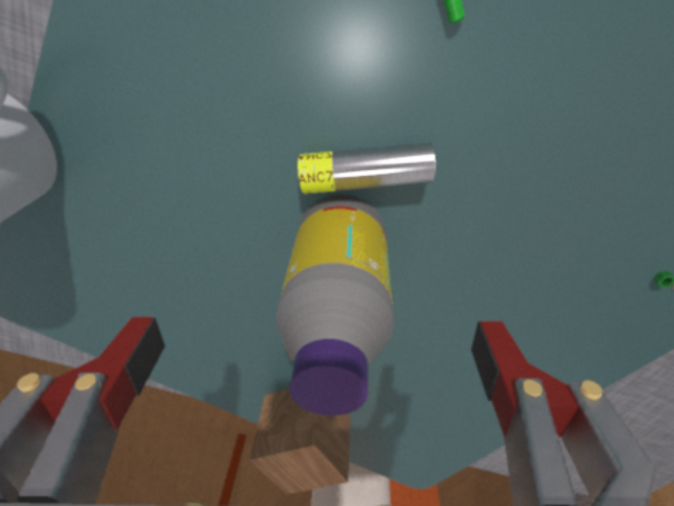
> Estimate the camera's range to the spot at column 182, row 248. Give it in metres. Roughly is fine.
0.26m
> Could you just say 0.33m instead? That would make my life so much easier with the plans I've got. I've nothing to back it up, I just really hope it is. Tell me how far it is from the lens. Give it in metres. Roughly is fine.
0.26m
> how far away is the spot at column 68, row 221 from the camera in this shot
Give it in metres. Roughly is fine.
0.25m
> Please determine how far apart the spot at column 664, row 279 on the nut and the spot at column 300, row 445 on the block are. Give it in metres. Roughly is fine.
0.27m
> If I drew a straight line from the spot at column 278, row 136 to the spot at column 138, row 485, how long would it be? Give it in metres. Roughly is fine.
2.52m
